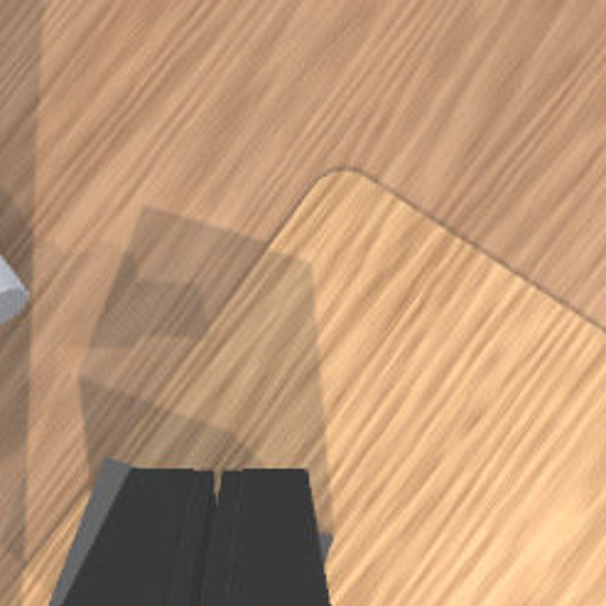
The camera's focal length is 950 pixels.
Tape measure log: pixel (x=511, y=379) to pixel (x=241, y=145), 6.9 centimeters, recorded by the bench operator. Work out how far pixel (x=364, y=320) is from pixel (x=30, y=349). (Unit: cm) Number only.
6.5
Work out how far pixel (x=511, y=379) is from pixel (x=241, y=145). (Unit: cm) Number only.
6.9
